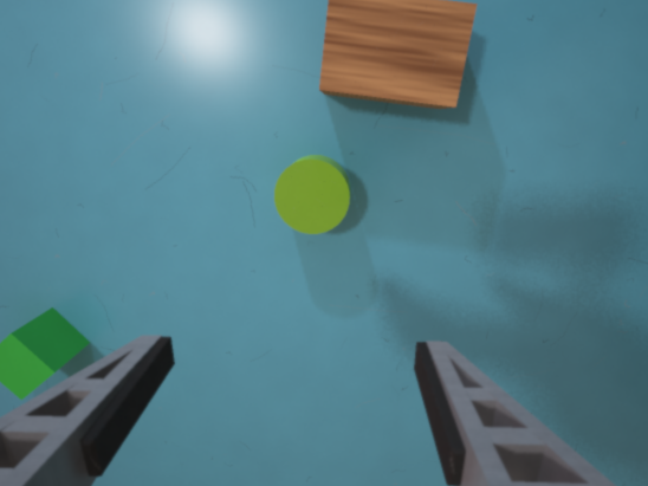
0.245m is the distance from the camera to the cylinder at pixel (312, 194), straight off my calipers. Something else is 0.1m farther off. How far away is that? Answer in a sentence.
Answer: That comes to 0.345m.
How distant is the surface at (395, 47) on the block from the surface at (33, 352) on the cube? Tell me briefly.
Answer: 0.315m
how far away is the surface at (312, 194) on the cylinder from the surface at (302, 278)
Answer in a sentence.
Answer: I get 0.077m.
